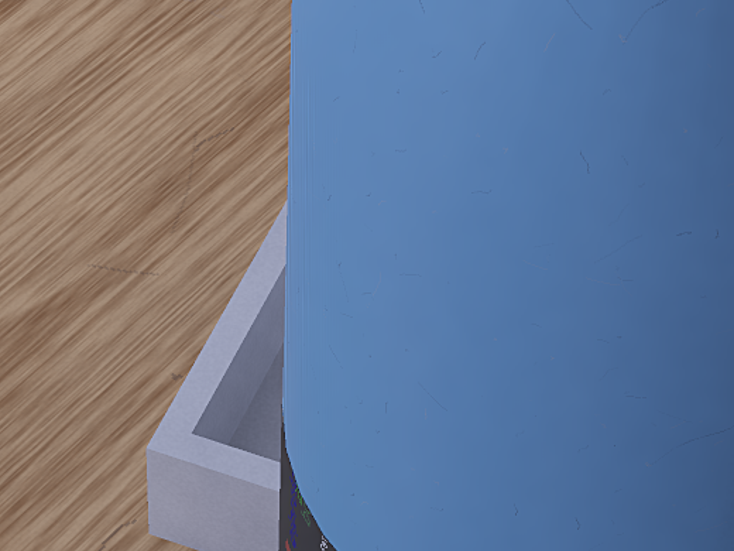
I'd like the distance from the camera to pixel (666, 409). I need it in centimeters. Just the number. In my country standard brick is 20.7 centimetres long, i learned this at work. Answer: 33.6
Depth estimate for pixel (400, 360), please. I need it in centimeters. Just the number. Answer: 34.8
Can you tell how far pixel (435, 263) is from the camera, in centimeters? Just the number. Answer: 33.1
